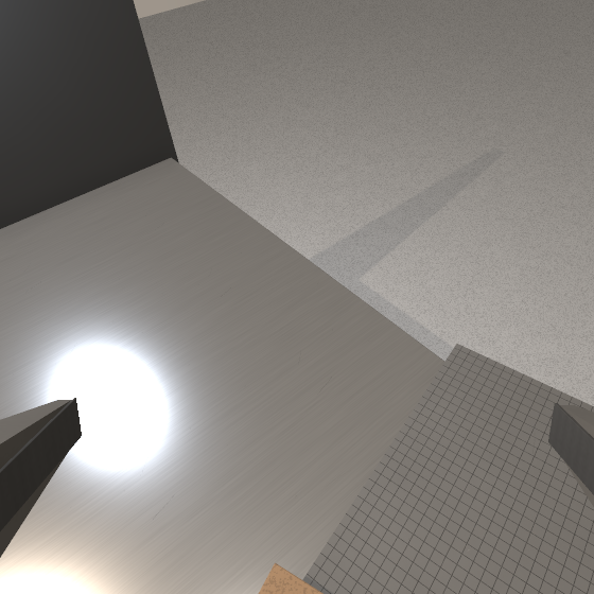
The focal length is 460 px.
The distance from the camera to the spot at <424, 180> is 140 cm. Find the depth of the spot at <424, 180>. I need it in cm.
It's 140 cm, as stated.
